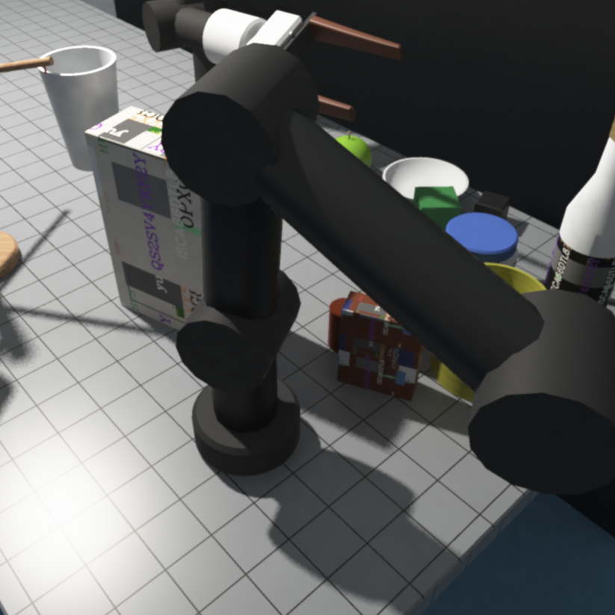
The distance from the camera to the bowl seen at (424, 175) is 91 centimetres.
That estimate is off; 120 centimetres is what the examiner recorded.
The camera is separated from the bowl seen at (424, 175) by 120 centimetres.
